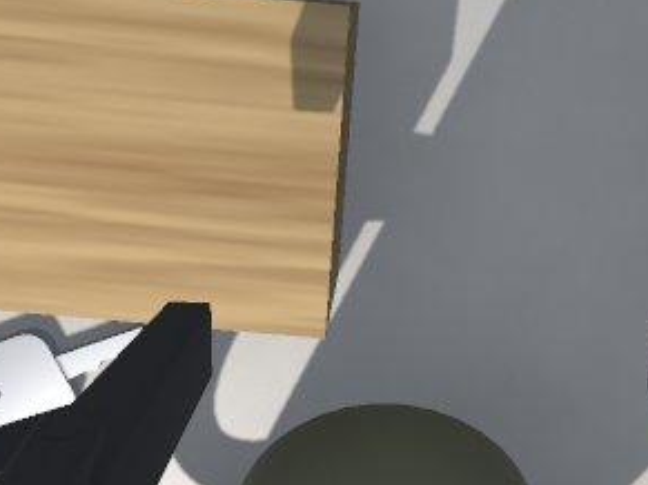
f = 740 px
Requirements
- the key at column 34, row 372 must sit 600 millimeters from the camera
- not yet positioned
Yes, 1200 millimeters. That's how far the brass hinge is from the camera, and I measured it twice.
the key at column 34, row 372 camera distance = 193 millimeters
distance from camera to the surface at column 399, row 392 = 190 millimeters
